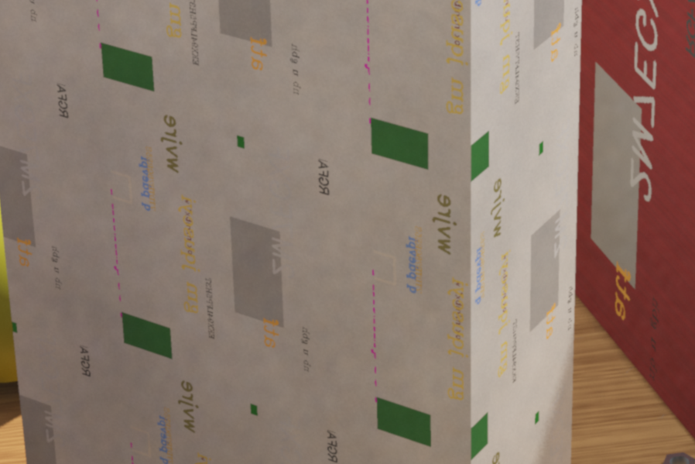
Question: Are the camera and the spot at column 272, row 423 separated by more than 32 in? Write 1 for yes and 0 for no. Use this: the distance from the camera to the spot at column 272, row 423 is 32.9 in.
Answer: 1

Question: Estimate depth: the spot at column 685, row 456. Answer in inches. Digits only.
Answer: 36.6

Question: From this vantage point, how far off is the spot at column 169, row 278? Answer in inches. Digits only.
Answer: 32.8

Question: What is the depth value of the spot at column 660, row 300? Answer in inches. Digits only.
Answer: 37.4

